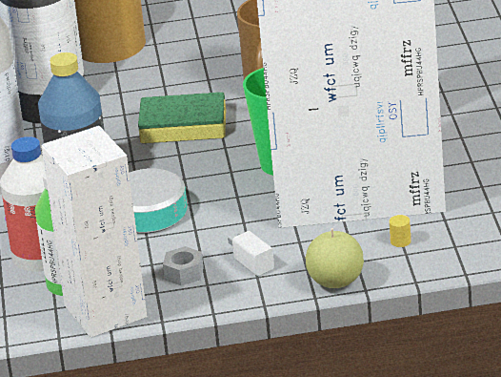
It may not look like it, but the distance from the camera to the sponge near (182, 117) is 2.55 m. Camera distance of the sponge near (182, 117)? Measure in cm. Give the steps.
Distance = 255.0 cm (your figure)
No estimate is needed, so the answer is 255.0 cm.
